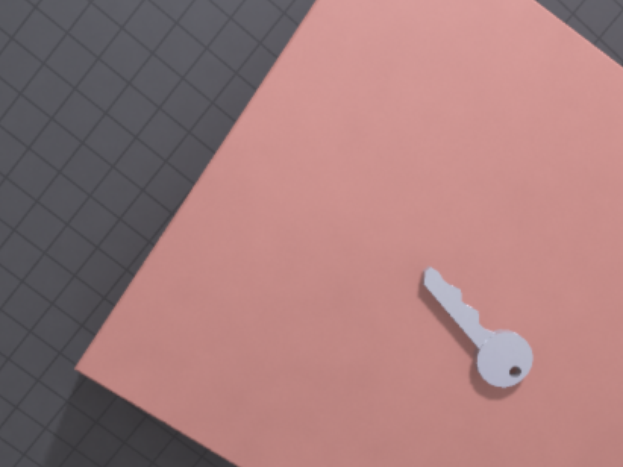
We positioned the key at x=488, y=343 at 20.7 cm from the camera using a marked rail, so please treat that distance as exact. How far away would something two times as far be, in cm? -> 41.4 cm
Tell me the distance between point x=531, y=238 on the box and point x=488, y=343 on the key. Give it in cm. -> Around 3.4 cm
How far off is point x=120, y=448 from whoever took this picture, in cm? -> Around 23 cm
